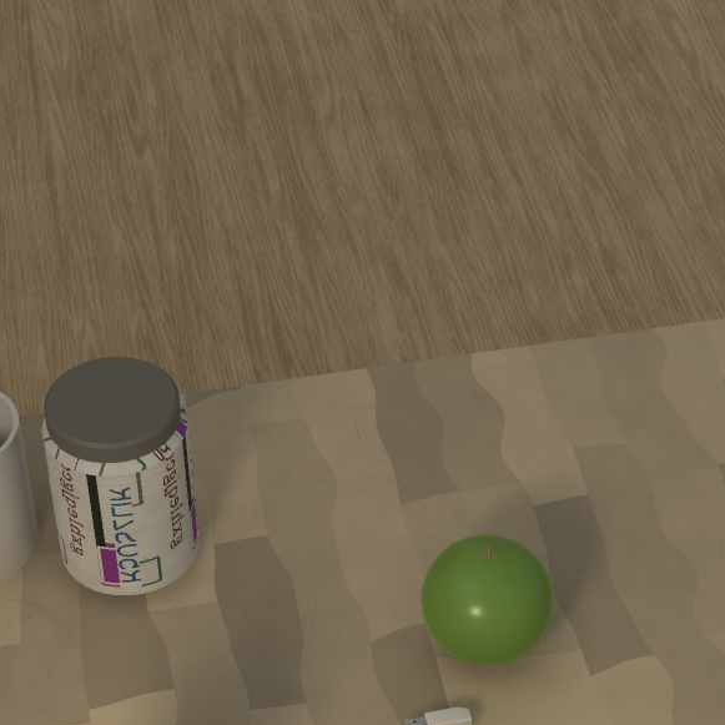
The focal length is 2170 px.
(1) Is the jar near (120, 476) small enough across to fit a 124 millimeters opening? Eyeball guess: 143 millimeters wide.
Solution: yes
